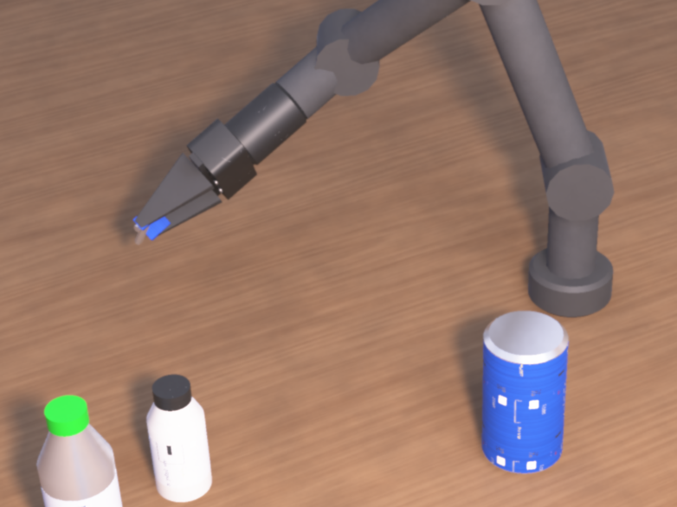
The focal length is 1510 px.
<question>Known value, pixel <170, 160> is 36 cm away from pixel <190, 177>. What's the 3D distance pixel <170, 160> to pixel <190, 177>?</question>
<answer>The direct distance between pixel <170, 160> and pixel <190, 177> works out to 36 cm.</answer>
